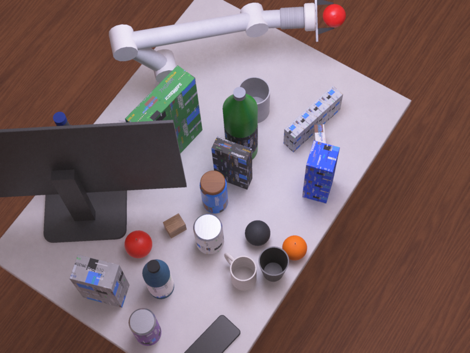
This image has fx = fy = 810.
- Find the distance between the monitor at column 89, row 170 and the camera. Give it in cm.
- 192 cm
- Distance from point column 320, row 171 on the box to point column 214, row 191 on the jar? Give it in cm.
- 27 cm
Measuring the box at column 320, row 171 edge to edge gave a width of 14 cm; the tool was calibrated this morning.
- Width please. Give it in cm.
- 14 cm
